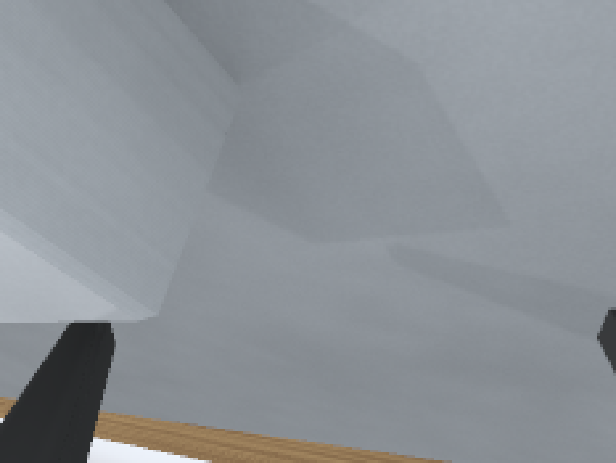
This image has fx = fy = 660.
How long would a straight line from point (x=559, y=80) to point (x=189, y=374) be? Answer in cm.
approx. 17.9 cm

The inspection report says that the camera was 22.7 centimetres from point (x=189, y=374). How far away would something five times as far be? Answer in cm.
113.5 cm

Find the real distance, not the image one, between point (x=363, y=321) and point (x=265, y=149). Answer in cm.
approx. 6.2 cm

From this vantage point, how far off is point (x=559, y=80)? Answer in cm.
approx. 7.6 cm

